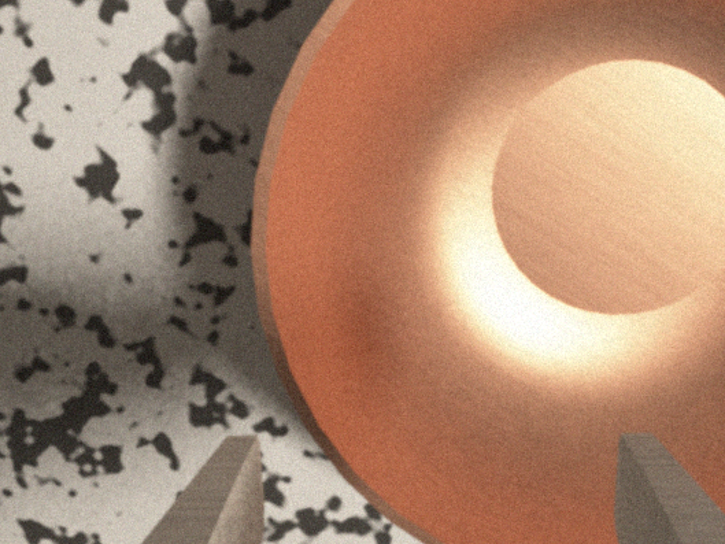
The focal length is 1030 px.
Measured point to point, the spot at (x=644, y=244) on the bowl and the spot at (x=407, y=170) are 2.5 in apart.
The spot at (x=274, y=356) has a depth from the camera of 8.5 in.
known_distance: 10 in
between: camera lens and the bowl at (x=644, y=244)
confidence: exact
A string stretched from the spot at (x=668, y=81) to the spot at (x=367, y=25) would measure 3.1 in.
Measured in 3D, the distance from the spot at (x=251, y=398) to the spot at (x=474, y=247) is 3 in.
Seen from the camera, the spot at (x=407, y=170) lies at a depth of 9.6 in.
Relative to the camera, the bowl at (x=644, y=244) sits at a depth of 10 in.
